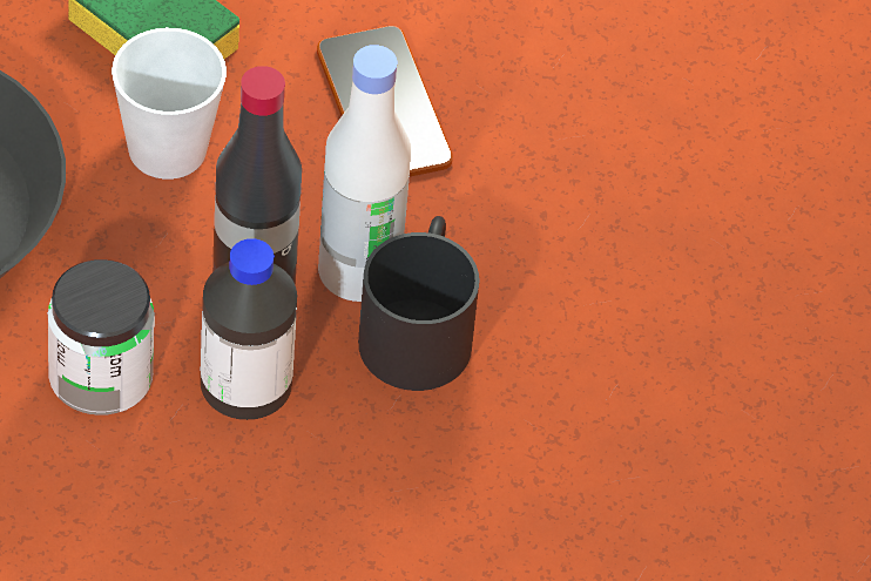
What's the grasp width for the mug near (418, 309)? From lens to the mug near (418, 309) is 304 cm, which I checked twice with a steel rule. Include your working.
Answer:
Distance from the camera ≈ 304.0 cm (your figure)
Endpoints: (361, 298), (476, 307)
Span in the image = √((476 - 361)² + (307 - 298)²) = 115 px
Focal length ≈ 4360 px
Physical span = distance from the camera × span in the image / focal length = 304.0 × 115 / 4360 = 8.0 cm
